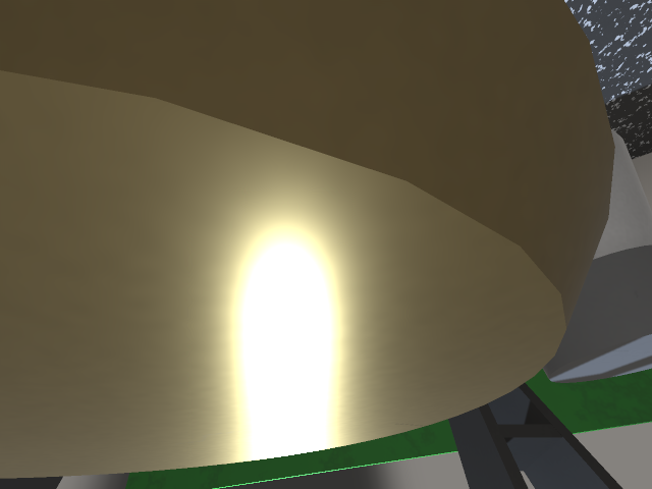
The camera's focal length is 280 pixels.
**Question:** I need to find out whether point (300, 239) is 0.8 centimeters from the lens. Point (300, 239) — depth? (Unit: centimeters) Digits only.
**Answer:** 0.6

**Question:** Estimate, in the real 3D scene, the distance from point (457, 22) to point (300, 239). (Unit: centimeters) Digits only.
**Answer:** 0.5

